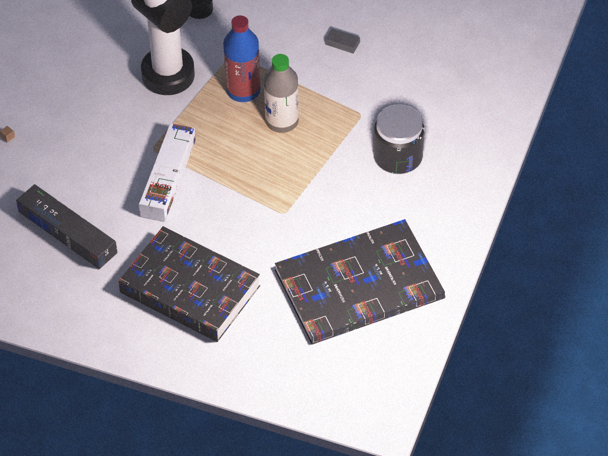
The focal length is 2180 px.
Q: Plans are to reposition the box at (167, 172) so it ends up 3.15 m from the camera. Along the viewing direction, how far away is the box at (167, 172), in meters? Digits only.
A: 3.84
